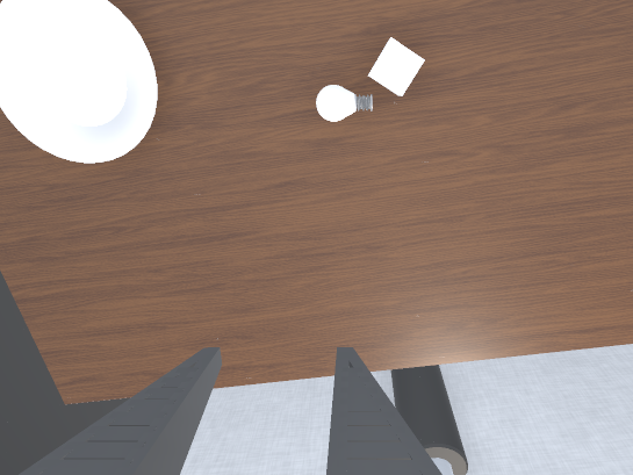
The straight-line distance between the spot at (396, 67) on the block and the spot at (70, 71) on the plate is 32.6 centimetres.
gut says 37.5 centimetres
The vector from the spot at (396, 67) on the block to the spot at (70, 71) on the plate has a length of 32.6 centimetres.
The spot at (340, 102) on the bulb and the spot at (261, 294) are 24.8 centimetres apart.
